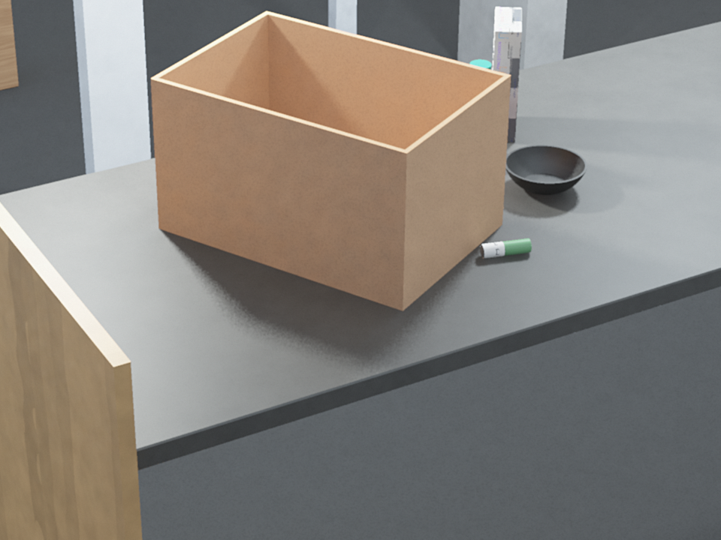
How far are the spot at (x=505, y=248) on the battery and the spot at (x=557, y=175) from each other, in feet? Around 0.8 feet
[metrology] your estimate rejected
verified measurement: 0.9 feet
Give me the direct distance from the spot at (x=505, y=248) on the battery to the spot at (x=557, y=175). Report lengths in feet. 0.9 feet
